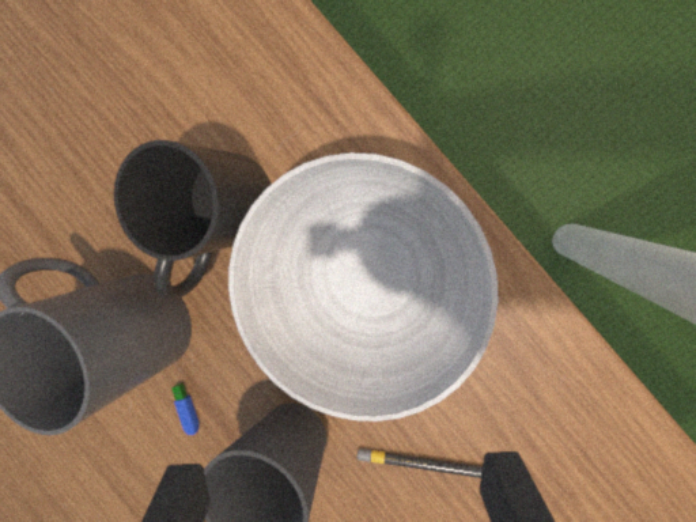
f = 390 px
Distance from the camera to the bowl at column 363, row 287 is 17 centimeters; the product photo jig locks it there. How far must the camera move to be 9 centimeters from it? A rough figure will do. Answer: That would be 8 centimeters.
